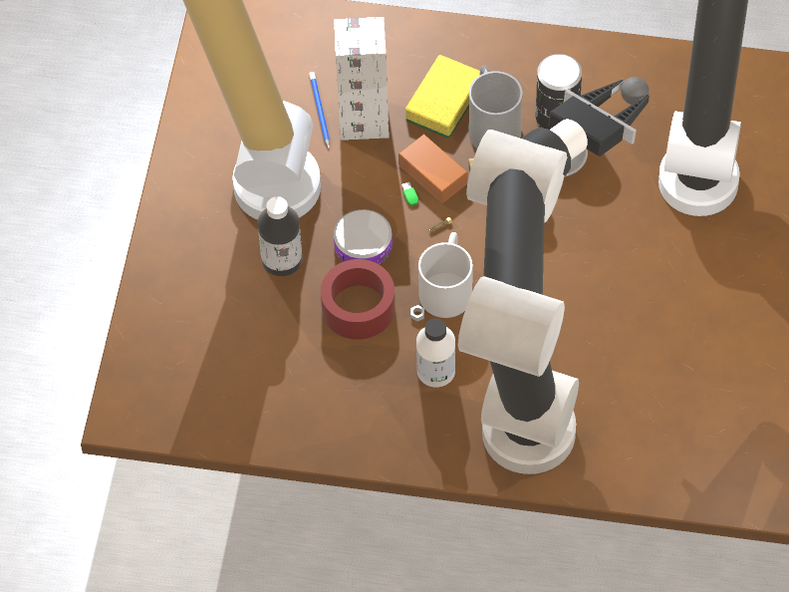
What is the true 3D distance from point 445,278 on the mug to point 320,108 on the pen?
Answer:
0.36 m
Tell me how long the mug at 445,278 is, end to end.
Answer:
0.11 m
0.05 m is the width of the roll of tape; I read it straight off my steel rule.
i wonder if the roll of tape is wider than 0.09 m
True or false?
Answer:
false
